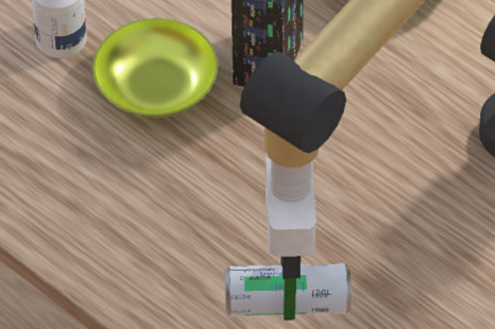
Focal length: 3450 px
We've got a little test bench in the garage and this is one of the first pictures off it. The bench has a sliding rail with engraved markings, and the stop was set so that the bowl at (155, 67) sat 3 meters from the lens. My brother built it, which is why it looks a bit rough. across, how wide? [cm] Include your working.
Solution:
Depth: about 300.0 cm (from the question)
Endpoints: (92, 67), (217, 67)
Apparent size = 217 - 92 = 125 px
Actual size = depth * apparent size / focal length = 300.0 * 125 / 3450 = 10.9 cm
